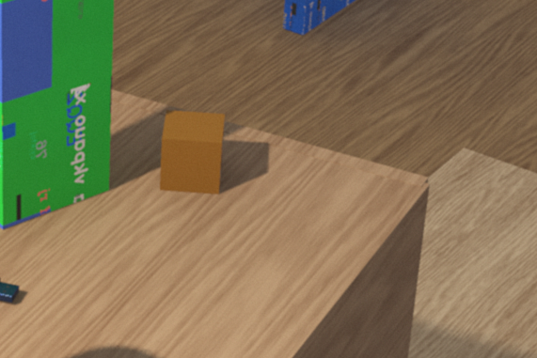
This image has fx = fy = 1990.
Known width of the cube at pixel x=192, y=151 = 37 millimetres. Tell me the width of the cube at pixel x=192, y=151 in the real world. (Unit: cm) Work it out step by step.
Real size ≈ 3.7 cm, as given
Answer: 3.7 cm
